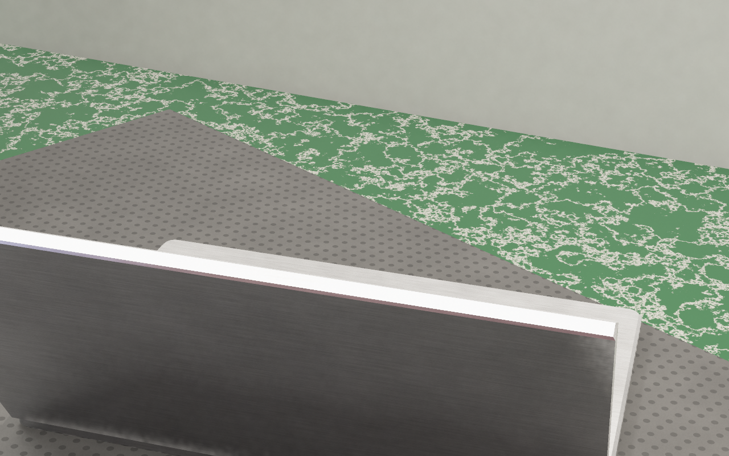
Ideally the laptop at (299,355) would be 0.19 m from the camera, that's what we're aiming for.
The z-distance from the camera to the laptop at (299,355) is 0.59 m.
